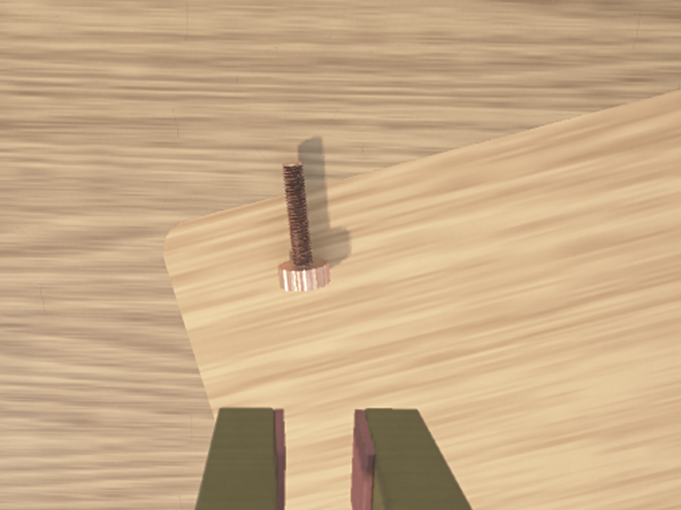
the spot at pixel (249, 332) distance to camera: 29.4 centimeters
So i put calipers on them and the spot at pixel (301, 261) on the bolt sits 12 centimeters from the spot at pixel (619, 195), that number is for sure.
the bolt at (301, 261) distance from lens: 26.9 centimeters
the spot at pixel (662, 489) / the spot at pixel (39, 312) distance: 26.1 centimeters
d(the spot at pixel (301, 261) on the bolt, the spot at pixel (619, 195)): 12 centimeters
